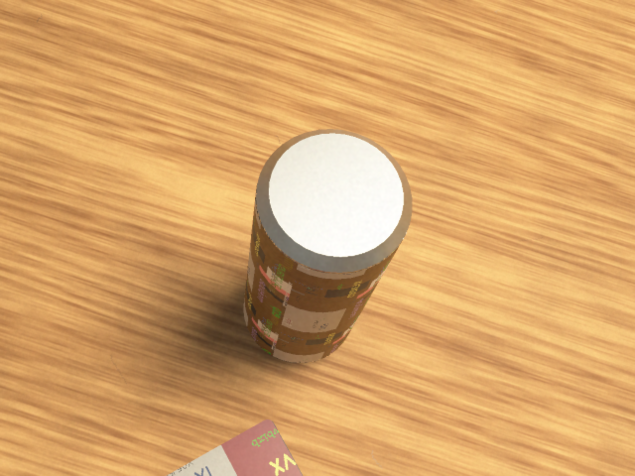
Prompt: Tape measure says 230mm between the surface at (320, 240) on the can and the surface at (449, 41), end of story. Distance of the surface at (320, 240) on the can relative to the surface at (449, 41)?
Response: 230mm

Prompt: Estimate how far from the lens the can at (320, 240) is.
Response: 247mm

